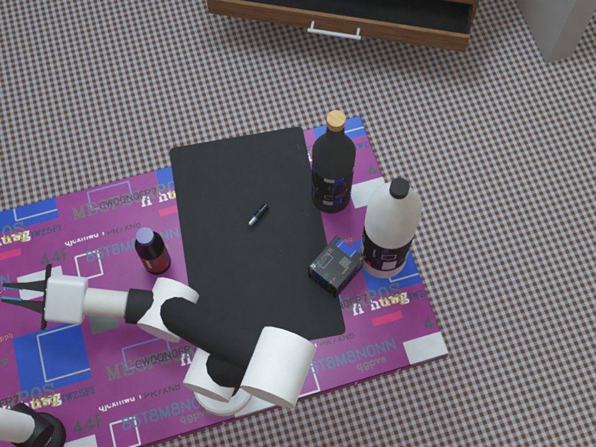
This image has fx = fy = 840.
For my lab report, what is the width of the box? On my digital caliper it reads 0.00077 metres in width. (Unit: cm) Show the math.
0.00077 metres can't be right, so I'll go by the picture.
Distance from the camera ≈ 152.3 cm
Opposite edges: (319, 285), (352, 247)
Size in pixels = √((352 − 319)² + (285 − 247)²) = 50 px
Real size = distance from the camera × size in pixels ÷ focal length = 152.3 × 50 ÷ 840 = 9.1 cm
